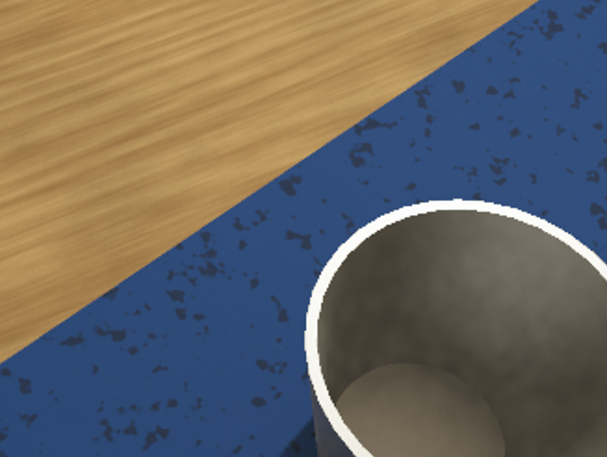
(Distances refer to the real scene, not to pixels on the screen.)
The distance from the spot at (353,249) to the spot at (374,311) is 4cm.
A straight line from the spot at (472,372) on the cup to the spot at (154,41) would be 18cm long.
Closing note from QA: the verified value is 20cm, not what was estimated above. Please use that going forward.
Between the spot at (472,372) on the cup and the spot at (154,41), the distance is 20cm.
